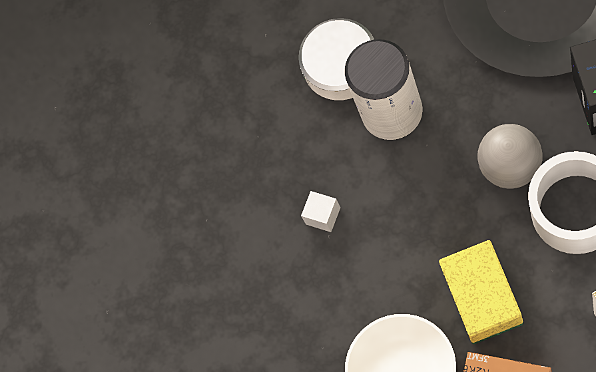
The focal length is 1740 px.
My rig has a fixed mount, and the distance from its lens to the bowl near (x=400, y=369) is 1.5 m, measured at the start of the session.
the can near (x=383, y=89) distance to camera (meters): 1.48
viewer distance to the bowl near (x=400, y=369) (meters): 1.5
